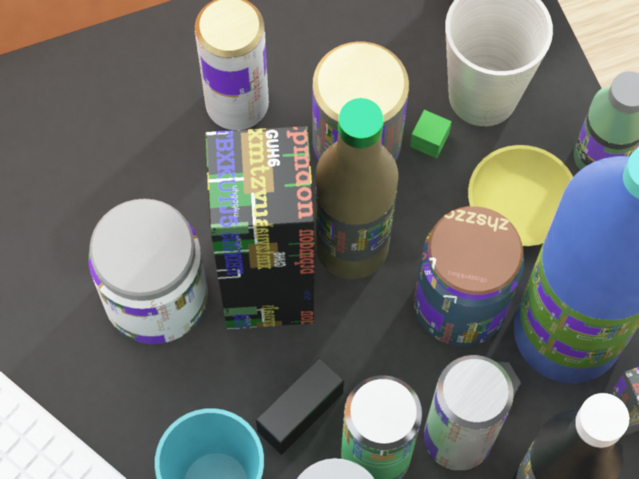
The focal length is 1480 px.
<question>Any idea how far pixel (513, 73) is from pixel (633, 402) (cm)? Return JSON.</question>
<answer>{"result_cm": 26.6}</answer>
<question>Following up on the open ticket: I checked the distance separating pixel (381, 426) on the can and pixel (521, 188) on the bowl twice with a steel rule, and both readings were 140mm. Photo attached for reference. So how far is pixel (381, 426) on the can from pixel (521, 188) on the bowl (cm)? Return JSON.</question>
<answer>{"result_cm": 14}</answer>
